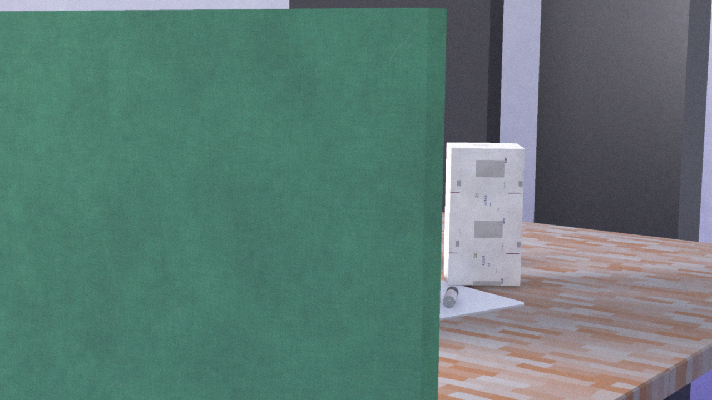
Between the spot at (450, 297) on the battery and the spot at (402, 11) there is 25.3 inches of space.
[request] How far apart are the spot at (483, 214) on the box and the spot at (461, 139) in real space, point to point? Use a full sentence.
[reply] Taking depth into account, the spot at (483, 214) on the box and the spot at (461, 139) are 64.6 inches apart.
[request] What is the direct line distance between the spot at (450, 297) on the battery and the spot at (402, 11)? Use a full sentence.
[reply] The Euclidean distance from the spot at (450, 297) on the battery to the spot at (402, 11) measures 25.3 inches.
